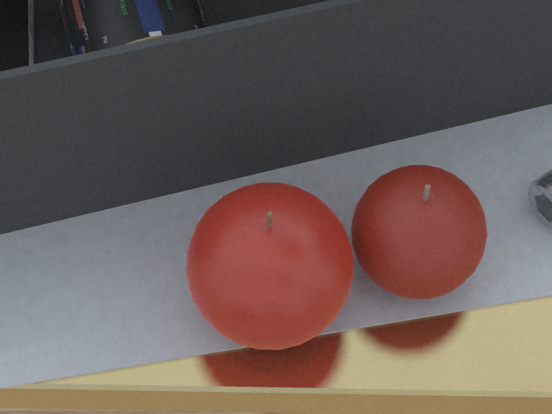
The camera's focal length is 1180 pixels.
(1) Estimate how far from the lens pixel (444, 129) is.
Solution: That's 25.3 in.
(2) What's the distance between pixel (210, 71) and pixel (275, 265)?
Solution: About 3.8 in, straight-line.
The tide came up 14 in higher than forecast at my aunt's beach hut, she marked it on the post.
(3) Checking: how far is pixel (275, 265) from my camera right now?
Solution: 20.4 in, roughly.
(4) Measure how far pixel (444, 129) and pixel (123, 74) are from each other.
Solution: Approximately 7.8 in.
